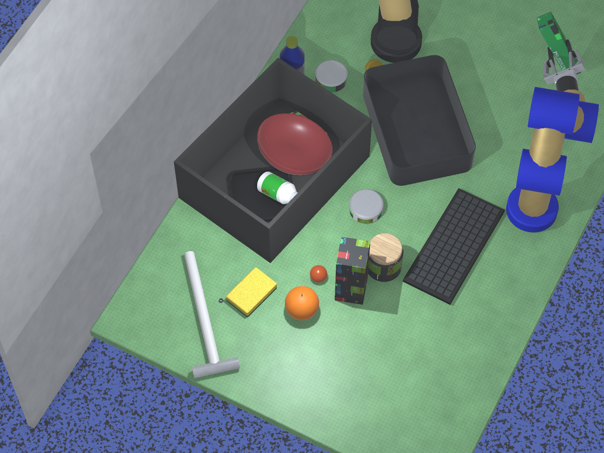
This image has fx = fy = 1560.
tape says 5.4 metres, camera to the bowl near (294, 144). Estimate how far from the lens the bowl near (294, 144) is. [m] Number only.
5.4
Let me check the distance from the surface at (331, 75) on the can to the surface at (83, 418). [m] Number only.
1.8
